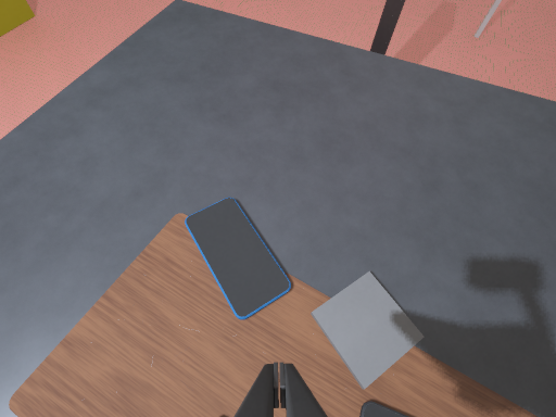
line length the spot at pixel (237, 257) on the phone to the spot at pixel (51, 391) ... 22 cm
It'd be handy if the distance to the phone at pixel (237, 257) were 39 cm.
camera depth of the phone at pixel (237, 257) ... 37 cm
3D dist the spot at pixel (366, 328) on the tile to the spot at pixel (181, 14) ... 73 cm
